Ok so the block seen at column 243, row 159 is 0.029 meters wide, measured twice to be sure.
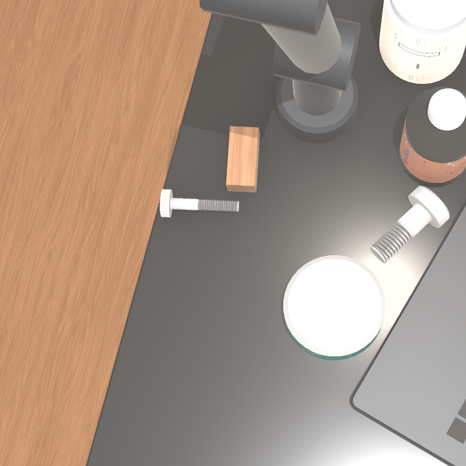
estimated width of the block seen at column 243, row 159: 0.029 meters
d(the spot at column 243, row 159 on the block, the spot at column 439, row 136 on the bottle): 0.199 meters
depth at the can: 1.102 meters
